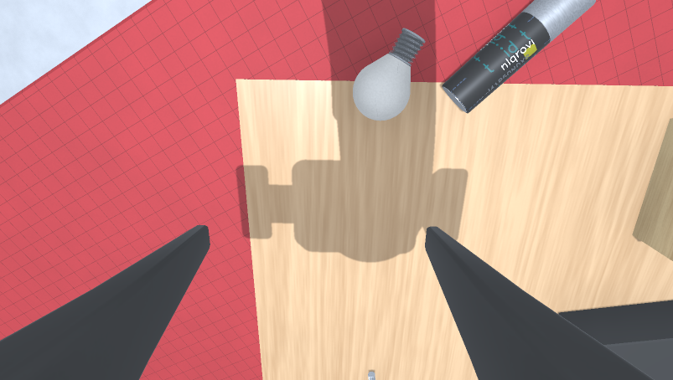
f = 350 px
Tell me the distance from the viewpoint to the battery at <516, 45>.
0.149 m.

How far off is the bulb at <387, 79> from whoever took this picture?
0.149 m.

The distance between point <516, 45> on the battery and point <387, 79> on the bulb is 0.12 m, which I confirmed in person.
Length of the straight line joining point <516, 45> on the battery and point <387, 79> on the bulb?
0.12 m.

